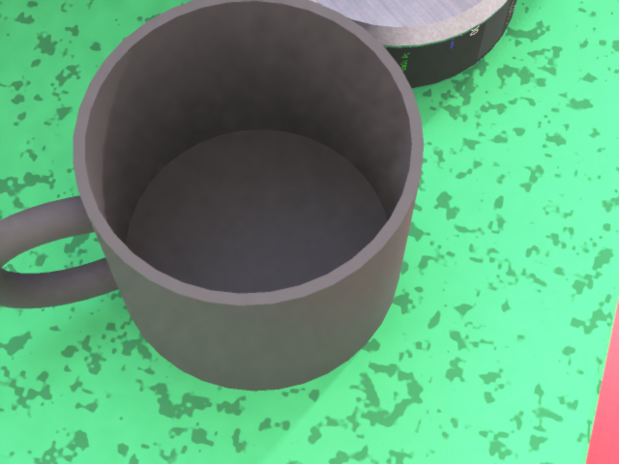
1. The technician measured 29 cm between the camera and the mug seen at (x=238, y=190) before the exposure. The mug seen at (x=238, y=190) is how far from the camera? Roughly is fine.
29 cm
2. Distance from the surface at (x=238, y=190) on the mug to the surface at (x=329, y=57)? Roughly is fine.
Approx. 5 cm
